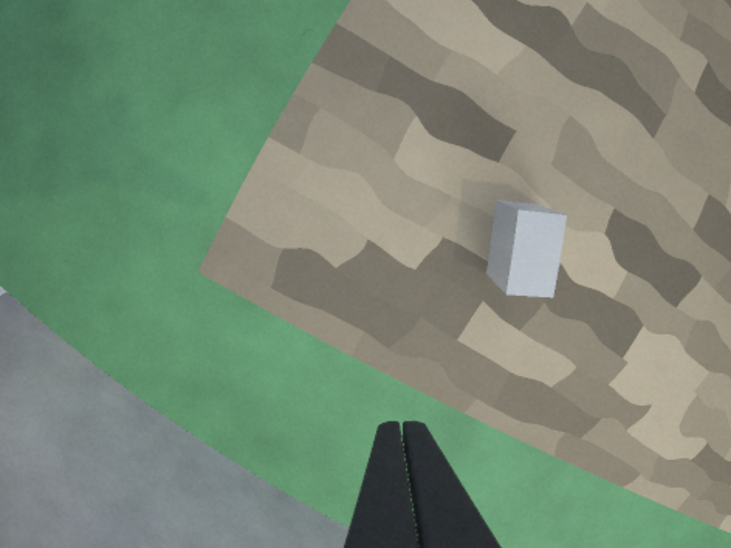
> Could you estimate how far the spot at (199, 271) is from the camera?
Approx. 23.2 centimetres.
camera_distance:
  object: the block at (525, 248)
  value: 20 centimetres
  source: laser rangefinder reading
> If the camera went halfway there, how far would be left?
10 centimetres.
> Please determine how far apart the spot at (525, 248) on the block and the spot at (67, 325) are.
Approx. 23.3 centimetres.
